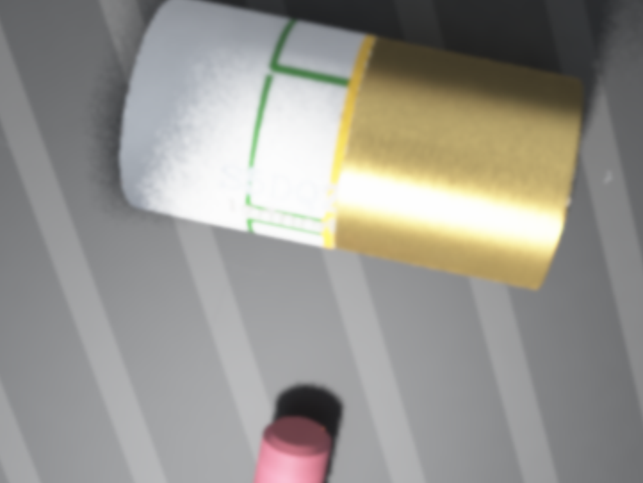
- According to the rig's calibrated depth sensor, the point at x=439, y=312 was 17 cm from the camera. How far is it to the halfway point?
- 8.5 cm.
